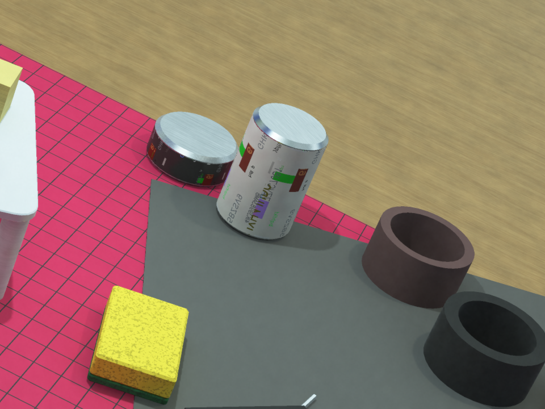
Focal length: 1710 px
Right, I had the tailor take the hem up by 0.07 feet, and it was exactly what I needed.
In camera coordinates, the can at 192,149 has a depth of 5 feet.
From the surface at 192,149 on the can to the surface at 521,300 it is 1 foot.
